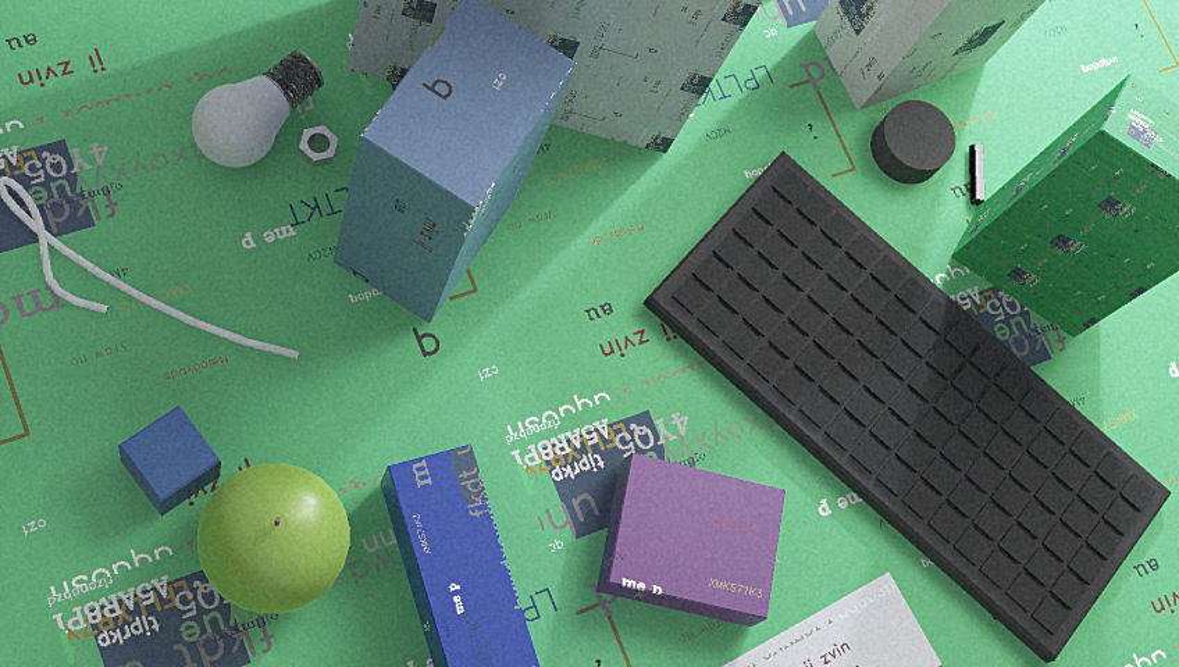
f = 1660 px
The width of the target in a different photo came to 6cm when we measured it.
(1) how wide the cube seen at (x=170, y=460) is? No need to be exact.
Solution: approximately 4cm
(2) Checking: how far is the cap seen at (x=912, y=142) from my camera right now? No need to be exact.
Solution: approximately 99cm
